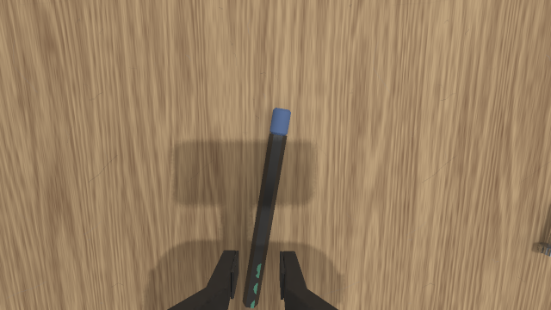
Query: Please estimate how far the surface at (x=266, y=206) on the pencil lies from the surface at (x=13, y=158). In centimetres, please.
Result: 12.5 cm
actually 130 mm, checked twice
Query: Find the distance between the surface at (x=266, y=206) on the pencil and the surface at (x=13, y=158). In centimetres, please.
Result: 13 cm
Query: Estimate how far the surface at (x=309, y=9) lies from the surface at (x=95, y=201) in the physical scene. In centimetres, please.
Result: 14.2 cm
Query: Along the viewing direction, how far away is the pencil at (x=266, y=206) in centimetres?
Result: 12.8 cm
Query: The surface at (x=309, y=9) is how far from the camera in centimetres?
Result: 12.1 cm
